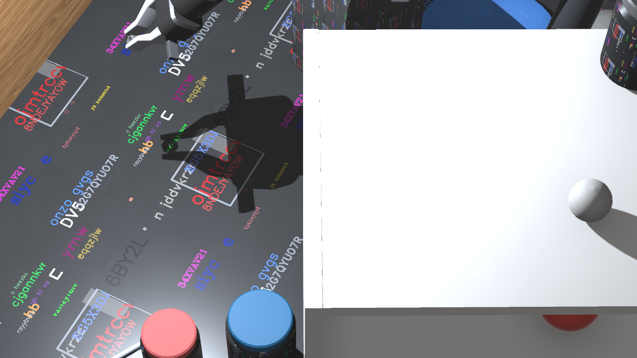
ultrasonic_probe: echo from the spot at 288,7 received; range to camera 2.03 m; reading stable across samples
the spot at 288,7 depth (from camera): 2.03 m.
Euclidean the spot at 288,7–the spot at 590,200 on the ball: 0.88 m.
